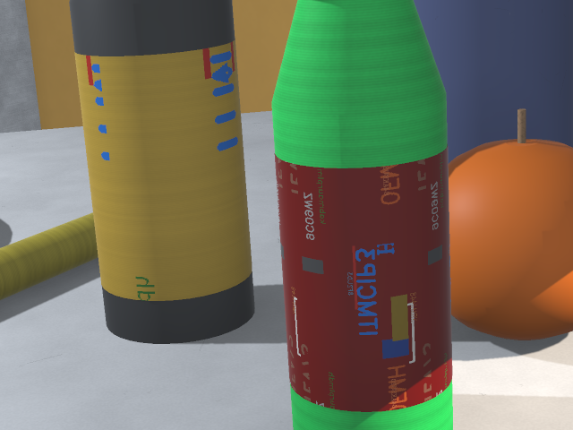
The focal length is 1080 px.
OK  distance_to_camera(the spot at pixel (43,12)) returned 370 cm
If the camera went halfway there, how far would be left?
185 cm.

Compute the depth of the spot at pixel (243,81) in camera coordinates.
326 cm.

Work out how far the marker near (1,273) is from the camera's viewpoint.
39 cm.

